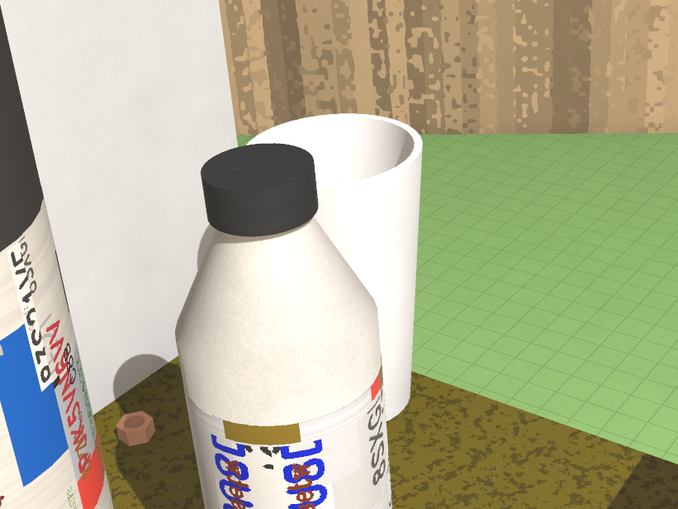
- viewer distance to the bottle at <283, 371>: 30.4 cm.
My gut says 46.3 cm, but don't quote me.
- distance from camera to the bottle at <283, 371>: 30.4 cm.
